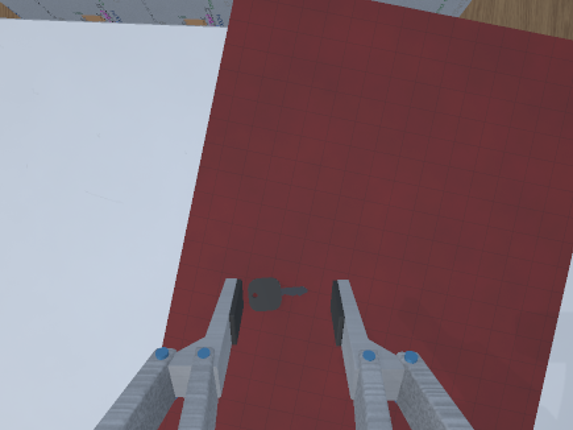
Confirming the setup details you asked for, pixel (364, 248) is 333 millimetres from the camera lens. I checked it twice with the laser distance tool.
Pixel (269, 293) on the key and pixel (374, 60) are 252 millimetres apart.
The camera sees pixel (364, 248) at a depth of 333 millimetres.
